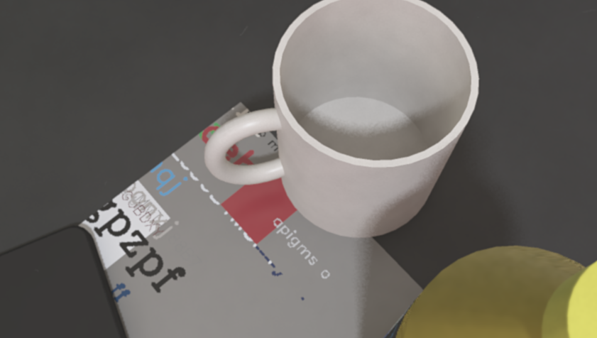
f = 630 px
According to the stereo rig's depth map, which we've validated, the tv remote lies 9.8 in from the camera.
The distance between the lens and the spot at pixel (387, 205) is 11.6 in.
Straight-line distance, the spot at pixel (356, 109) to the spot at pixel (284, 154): 3.2 in.
